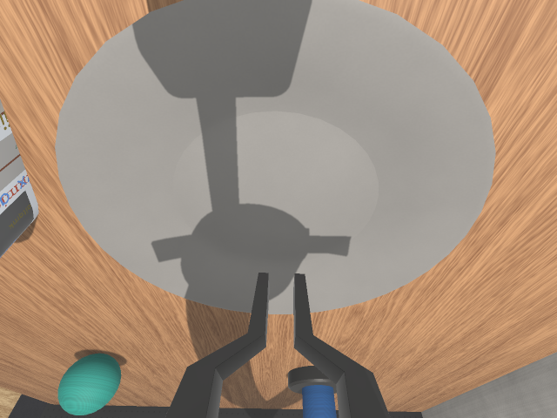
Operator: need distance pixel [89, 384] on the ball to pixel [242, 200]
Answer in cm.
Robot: 34cm
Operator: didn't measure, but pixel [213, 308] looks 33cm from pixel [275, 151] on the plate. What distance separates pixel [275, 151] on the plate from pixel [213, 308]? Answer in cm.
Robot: 19cm
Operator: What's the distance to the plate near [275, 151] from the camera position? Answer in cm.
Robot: 13cm
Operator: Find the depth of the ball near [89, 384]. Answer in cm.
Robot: 32cm
